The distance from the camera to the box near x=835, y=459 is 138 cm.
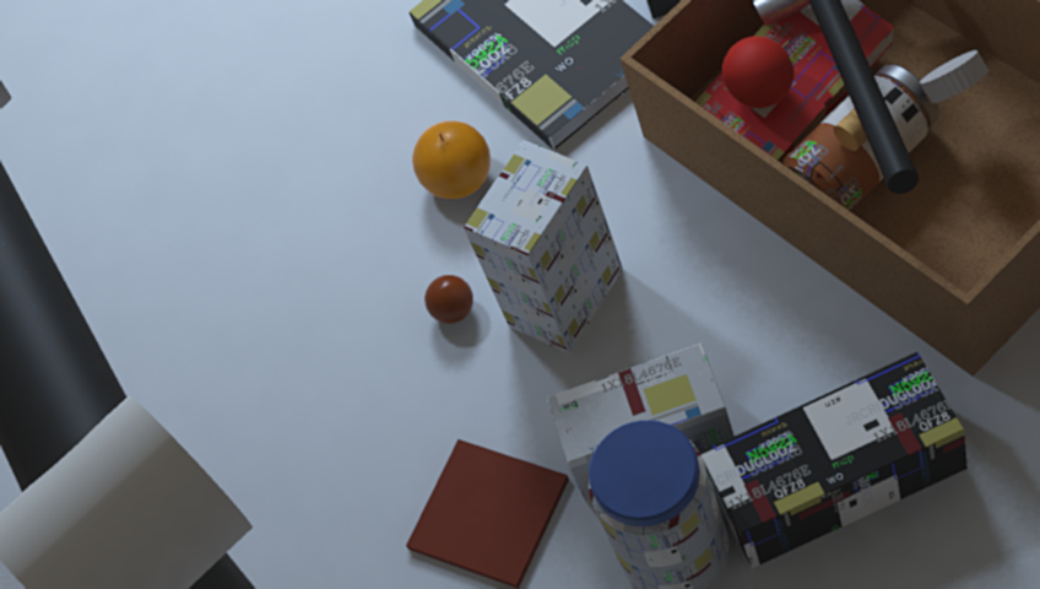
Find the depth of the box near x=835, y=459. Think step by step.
Depth = 138.0 cm, as given
There's nothing to calculate: the depth is 138.0 cm.
